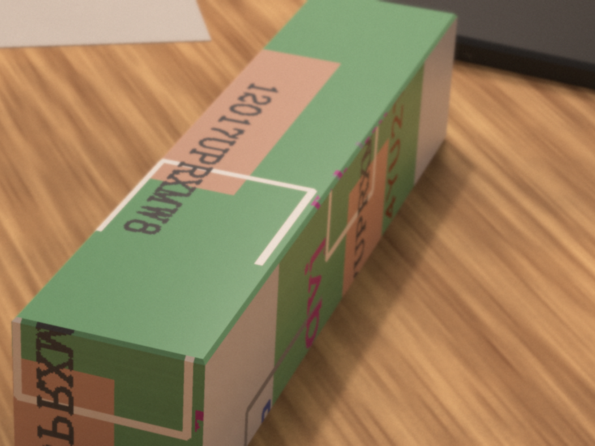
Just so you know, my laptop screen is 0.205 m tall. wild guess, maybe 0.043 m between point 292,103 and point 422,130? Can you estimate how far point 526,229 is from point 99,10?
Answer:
roughly 0.182 m
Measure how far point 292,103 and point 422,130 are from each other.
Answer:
roughly 0.054 m
